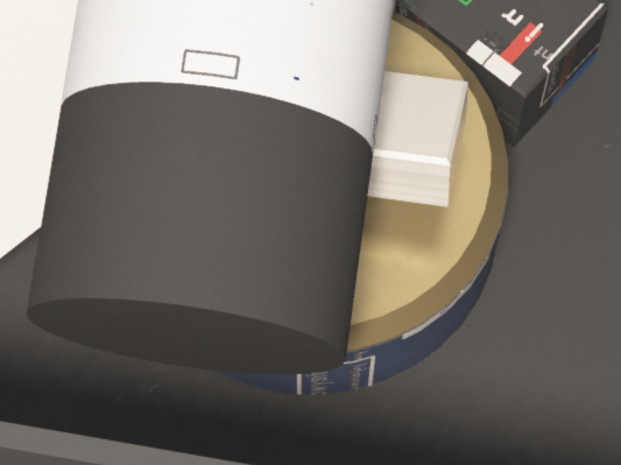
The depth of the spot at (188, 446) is 48 centimetres.
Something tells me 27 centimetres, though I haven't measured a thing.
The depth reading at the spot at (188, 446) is 48 centimetres.
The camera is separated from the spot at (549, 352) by 49 centimetres.
